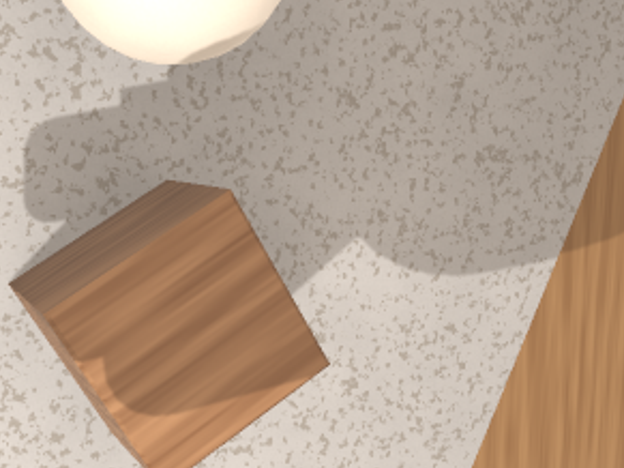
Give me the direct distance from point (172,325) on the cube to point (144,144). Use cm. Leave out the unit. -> 6.2
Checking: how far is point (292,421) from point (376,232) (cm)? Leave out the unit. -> 6
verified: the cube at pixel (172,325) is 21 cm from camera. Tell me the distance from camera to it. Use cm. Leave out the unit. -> 21
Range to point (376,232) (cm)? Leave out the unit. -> 28.5
